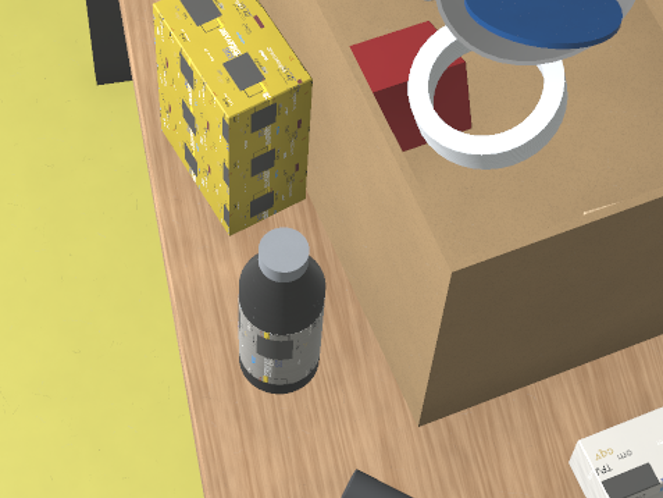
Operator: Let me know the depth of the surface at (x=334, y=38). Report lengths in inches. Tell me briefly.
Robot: About 42.7in from the camera.
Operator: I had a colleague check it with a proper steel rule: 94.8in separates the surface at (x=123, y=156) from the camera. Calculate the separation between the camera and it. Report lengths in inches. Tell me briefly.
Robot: 94.8in.
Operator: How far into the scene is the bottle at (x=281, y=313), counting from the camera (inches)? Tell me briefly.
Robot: Depth: 46.3in.
